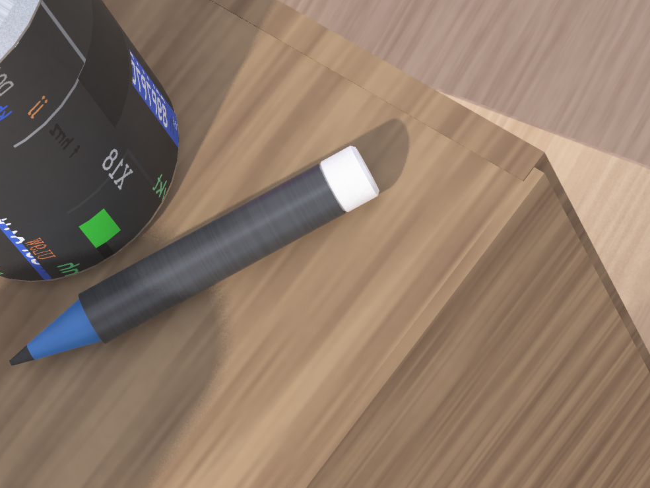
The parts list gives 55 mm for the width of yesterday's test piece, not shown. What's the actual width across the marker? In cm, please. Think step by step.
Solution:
Distance from the camera: about 91.2 cm
Edges: (175, 241), (202, 290)
Size in the image = sqrt((202 - 175)^2 + (290 - 241)^2) = 56 px
Focal length: about 3370 px
Real size = distance from the camera * size in the image / focal length = 91.2 * 56 / 3370 = 1.5 cm
